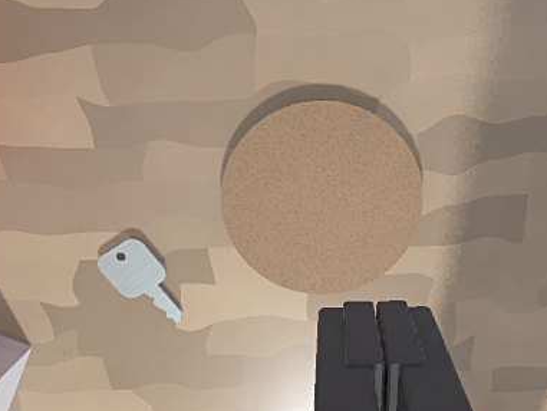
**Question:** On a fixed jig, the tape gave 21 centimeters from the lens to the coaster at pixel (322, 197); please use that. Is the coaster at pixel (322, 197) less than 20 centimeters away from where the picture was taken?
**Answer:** no

